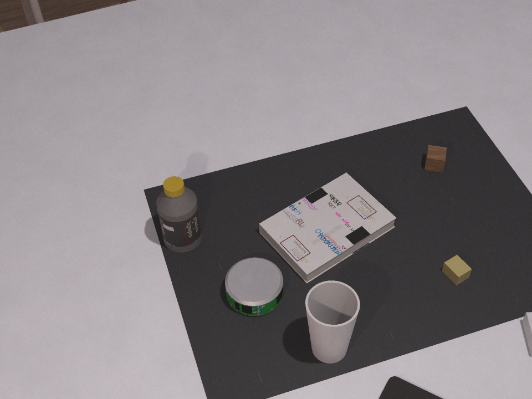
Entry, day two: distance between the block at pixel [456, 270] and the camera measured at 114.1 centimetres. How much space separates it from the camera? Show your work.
Depth ≈ 114.1 cm (given)
No estimate is needed, so the answer is 114.1 cm.
